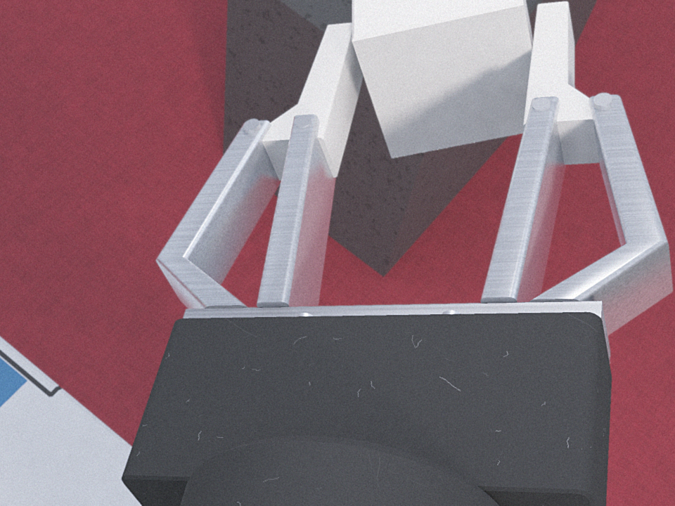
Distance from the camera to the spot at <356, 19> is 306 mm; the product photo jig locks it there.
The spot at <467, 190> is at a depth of 1593 mm.
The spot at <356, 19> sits 306 mm from the camera.
